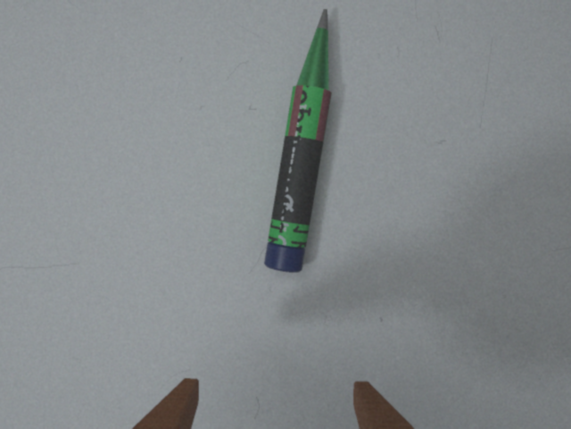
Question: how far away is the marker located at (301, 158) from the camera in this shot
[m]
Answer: 0.212 metres

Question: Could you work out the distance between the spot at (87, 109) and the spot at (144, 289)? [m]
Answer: 0.076 metres

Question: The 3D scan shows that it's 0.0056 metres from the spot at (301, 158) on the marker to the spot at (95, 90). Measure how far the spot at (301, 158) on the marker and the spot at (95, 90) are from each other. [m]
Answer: That 0.0056 metres doesn't fit this picture. I'd estimate 0.086 metres.

